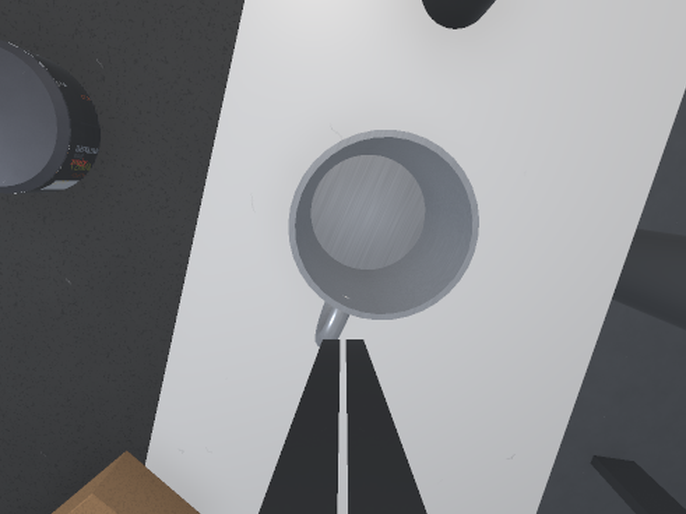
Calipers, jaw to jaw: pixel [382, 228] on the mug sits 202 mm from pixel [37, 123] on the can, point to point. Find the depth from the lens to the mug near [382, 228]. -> 233 mm from the camera.
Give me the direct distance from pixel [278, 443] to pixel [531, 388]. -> Straight line: 197 mm.
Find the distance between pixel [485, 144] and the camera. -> The depth is 227 mm.
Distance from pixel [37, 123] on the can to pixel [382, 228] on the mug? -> You said it's 202 mm.
